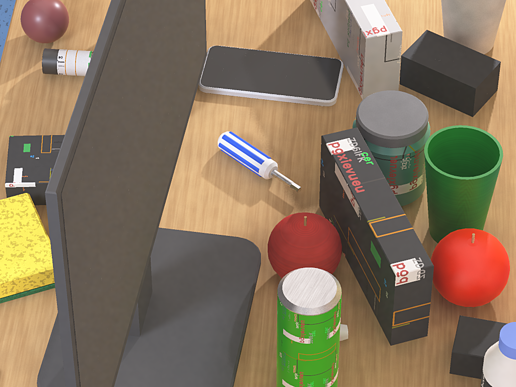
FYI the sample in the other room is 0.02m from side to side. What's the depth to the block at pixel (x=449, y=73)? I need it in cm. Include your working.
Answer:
Physical size ≈ 6.2 cm
Edges: (436, 100), (462, 44)
Size in pixels = √((462 − 436)² + (100 − 44)²) = 62 px
Focal length ≈ 1960 px
Distance from the camera = focal length × physical size / size in pixels = 1960 × 6.2 / 62 = 196.0 cm
